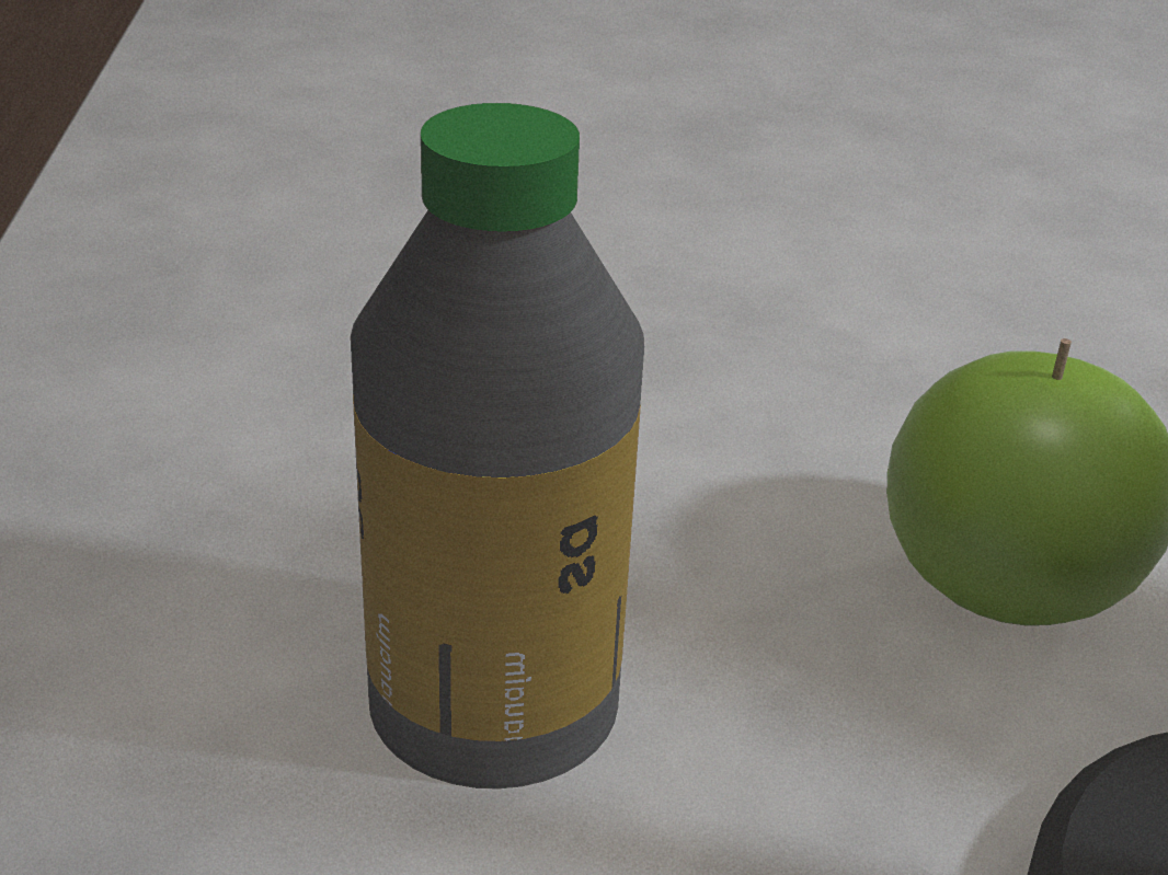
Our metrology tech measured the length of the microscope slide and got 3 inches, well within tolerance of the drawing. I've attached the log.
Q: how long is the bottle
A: 5.9 inches
